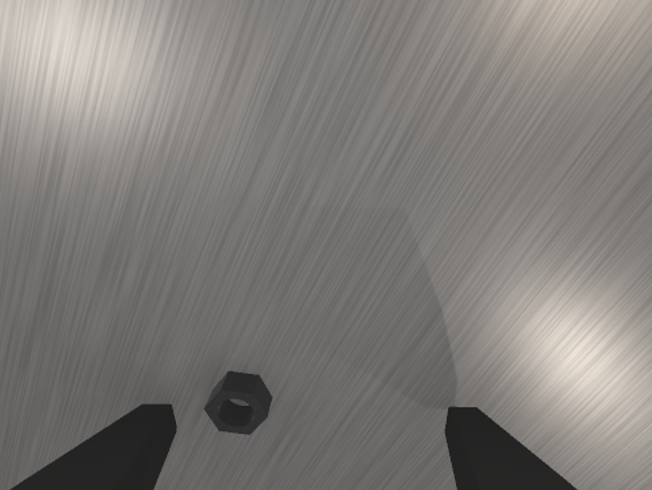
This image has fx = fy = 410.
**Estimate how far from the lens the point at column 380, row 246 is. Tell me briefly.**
The camera is 4.1 inches from the point at column 380, row 246.

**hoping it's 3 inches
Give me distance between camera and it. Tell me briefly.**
The point at column 380, row 246 sits about 4.1 inches away.

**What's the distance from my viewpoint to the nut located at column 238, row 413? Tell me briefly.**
Estimated at 4.9 inches.

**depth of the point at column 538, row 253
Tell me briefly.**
Roughly 4 inches.

